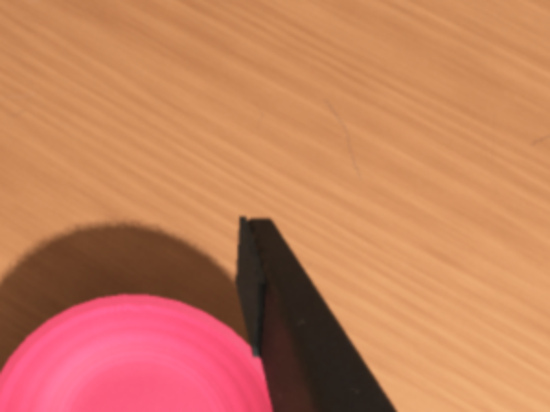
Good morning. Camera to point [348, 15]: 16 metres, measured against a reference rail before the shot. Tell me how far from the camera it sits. It looks closer to 0.287 metres, so I'd double-check that 16 metres.
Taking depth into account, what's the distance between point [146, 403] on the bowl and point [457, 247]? about 0.114 metres
